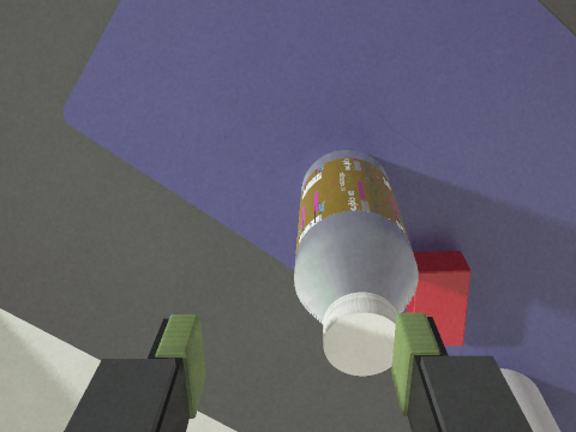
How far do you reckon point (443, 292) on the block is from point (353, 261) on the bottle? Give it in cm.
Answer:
14 cm
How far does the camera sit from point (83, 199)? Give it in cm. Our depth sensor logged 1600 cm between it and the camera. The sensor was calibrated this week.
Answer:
I think there's been a mix-up: it looks like 33 cm, not 1600 cm.
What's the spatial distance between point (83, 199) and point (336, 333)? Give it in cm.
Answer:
I get 22 cm.
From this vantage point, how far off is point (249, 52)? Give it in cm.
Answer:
It's roughly 28 cm from the lens.
